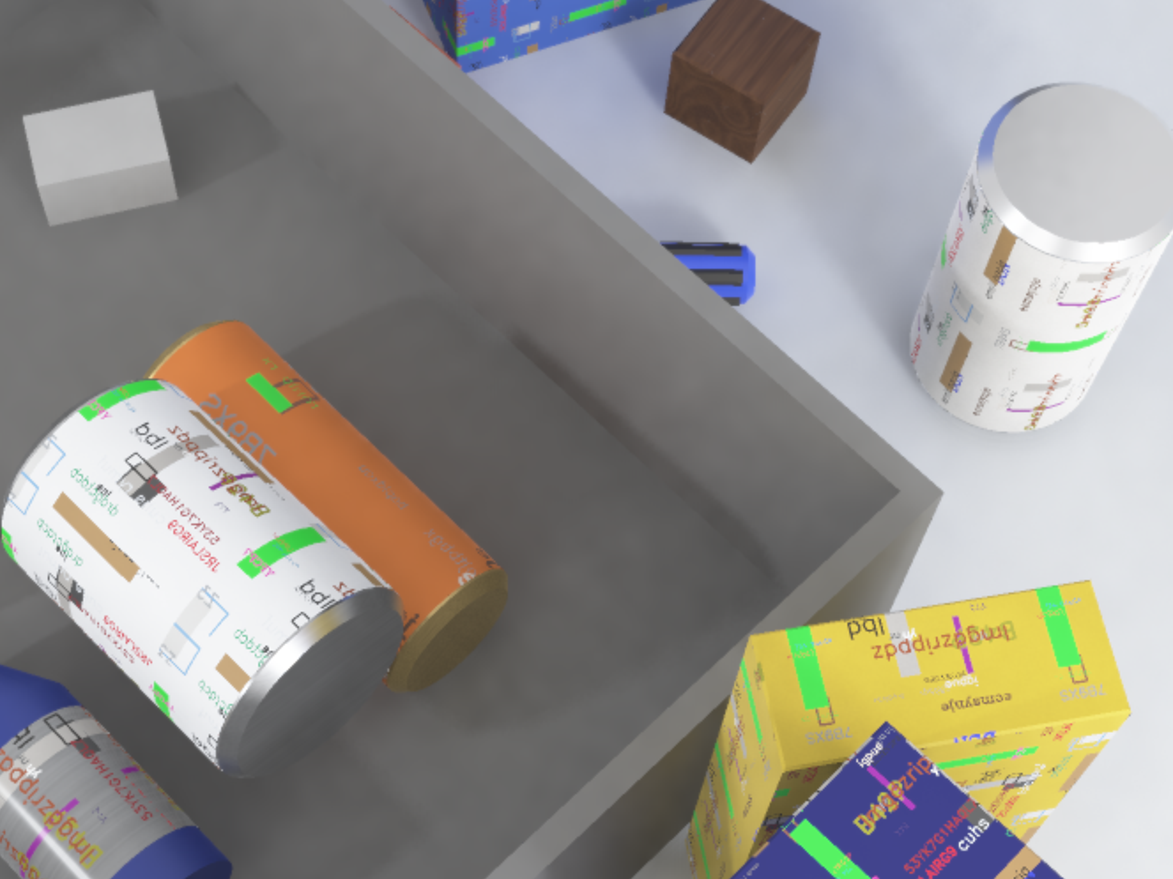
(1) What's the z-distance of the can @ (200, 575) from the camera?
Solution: Approx. 0.644 m
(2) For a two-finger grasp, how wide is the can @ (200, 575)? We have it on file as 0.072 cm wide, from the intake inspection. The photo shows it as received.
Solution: 0.072 cm can't be right. It looks like about 0.072 m.
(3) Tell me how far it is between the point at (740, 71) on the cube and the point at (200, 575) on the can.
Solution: Approx. 0.292 m
